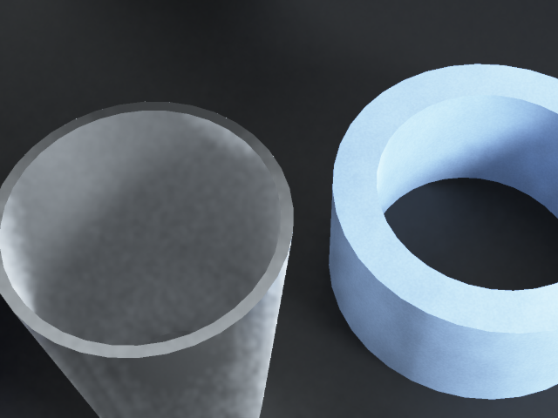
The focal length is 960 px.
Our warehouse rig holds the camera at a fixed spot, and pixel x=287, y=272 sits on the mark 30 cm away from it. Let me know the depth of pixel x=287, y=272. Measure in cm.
30 cm.
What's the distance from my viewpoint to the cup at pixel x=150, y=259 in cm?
Around 25.7 cm.
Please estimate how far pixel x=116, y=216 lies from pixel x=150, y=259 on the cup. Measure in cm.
Around 2.2 cm.
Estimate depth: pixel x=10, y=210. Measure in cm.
Around 20.4 cm.
